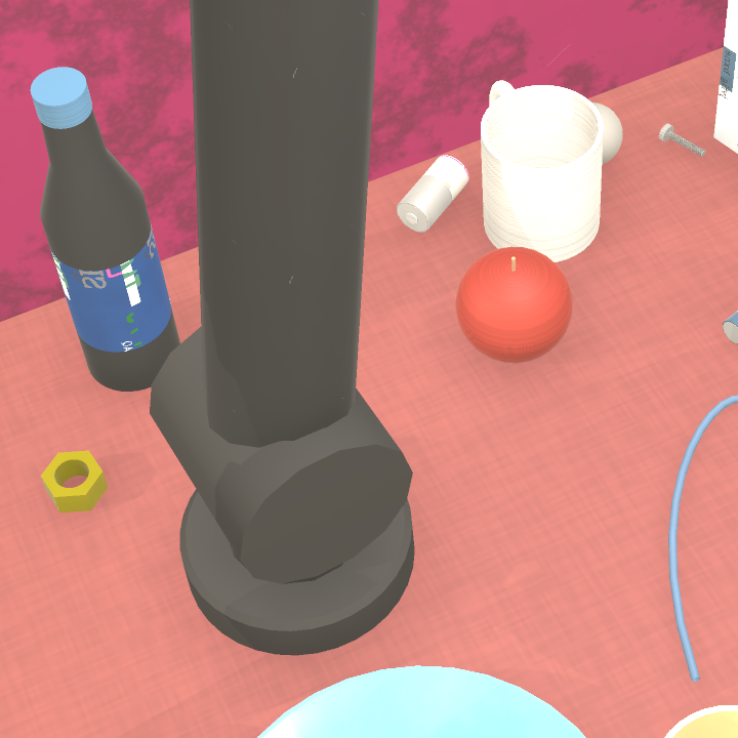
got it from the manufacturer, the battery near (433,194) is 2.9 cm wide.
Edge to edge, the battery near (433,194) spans 2.9 cm.
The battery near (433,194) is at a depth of 138.6 cm.
